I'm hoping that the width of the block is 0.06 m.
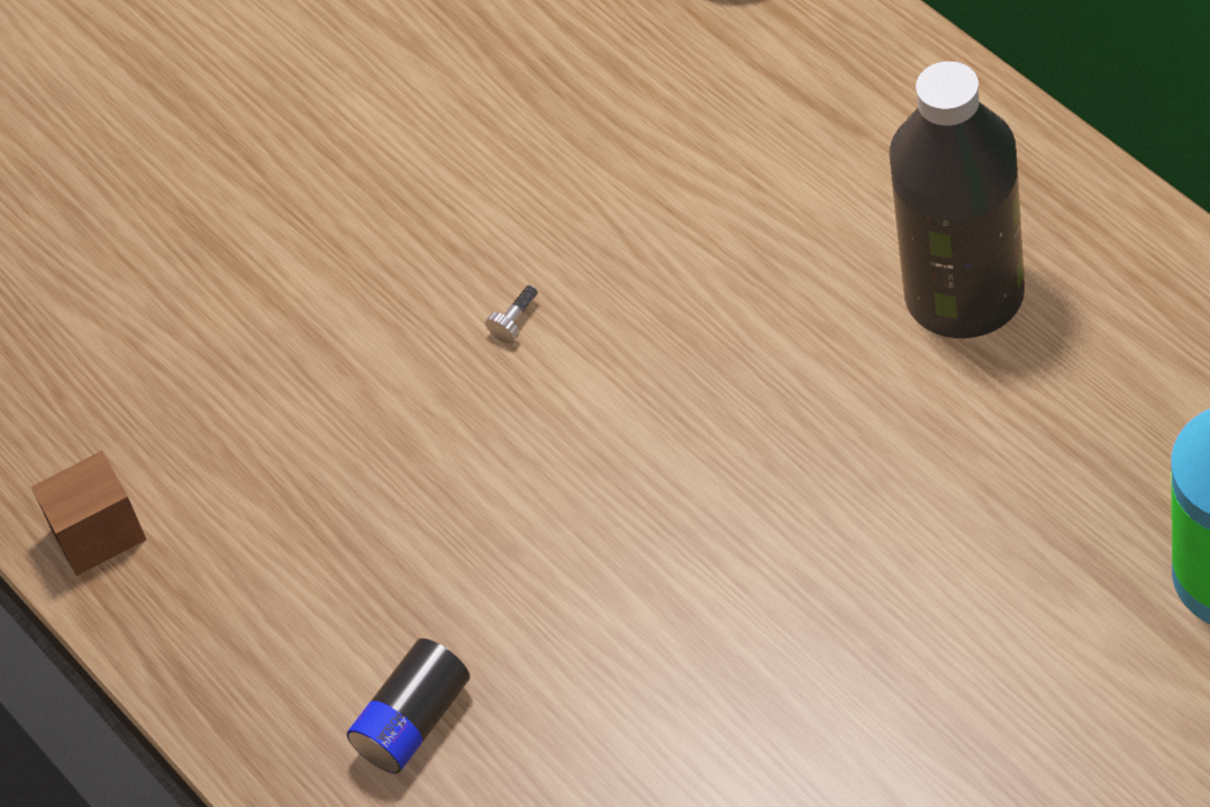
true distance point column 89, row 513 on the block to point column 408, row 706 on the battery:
0.21 m
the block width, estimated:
0.04 m
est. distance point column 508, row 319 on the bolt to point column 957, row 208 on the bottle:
0.26 m
